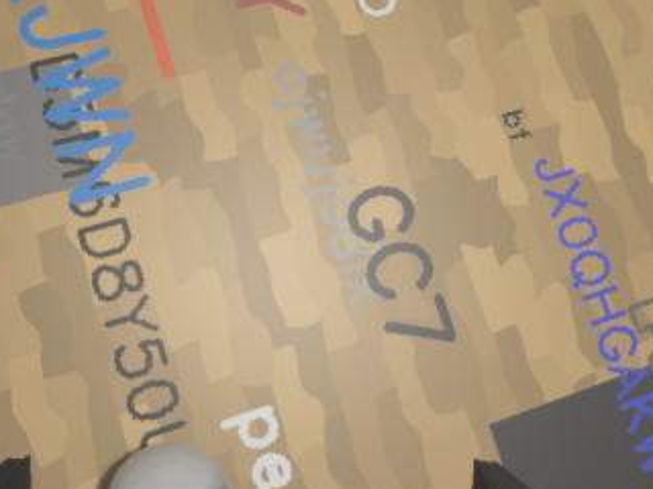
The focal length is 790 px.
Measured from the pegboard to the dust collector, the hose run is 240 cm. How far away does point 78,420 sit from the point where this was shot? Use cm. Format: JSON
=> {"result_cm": 23.6}
